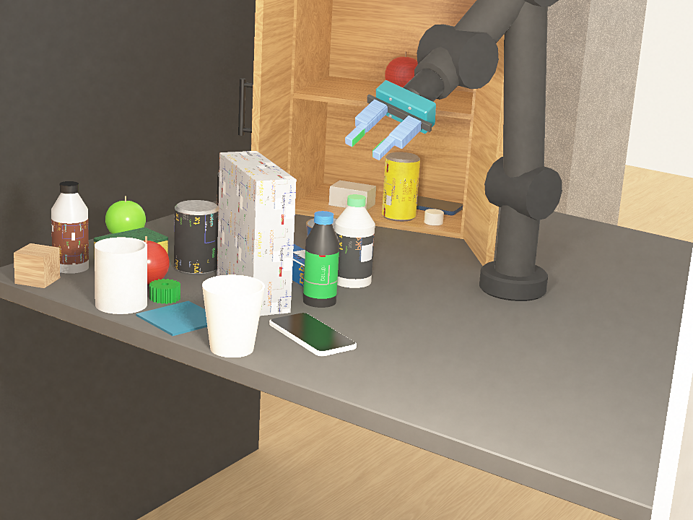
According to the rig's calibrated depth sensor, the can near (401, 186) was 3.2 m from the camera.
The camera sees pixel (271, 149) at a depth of 3.11 m.
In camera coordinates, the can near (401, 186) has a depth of 3.2 m.
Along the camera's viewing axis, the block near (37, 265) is 2.65 m out.
